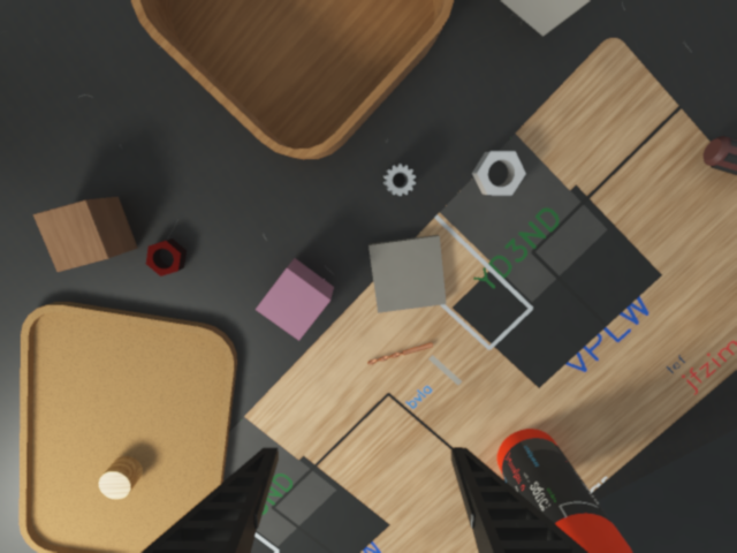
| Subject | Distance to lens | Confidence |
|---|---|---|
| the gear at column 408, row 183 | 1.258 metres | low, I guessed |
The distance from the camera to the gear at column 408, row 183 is 0.345 metres.
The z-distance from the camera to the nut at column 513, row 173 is 0.355 metres.
